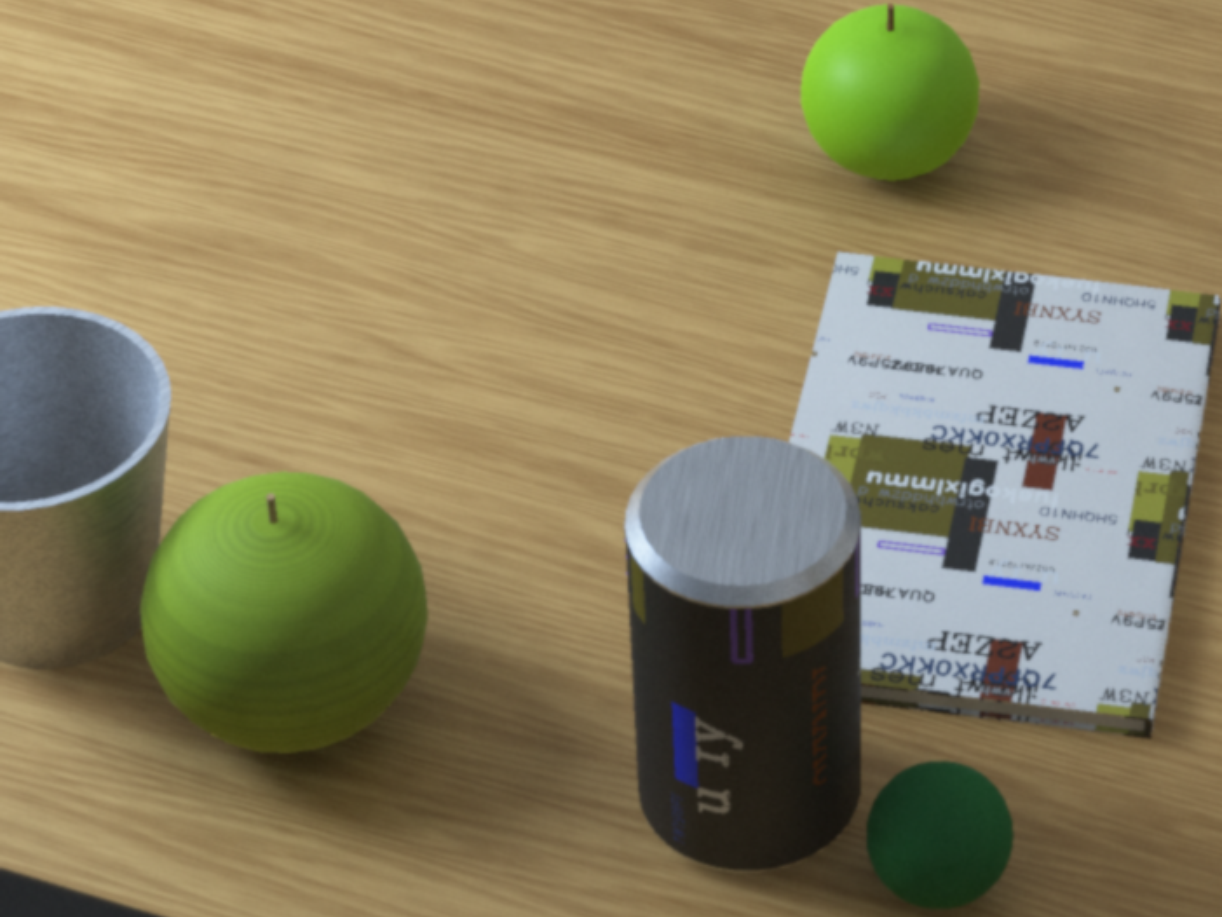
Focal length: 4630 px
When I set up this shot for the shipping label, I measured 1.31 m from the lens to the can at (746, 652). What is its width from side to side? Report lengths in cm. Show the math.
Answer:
Depth = 131.0 cm, as given
Endpoints: (631, 654), (860, 654)
Apparent size = 860 - 631 = 229 px
True size = depth * apparent size / focal length = 131.0 * 229 / 4630 = 6.5 cm
